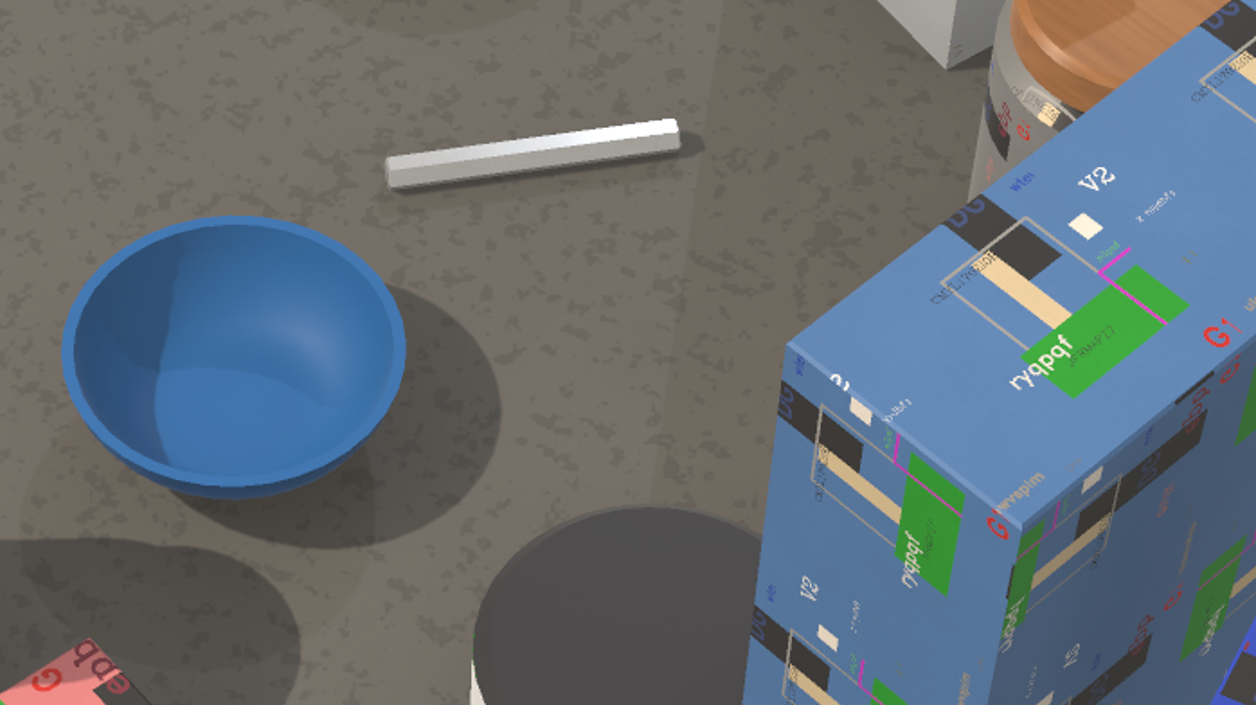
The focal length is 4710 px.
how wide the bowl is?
0.084 m
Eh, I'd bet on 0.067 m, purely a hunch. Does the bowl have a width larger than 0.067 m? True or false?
true
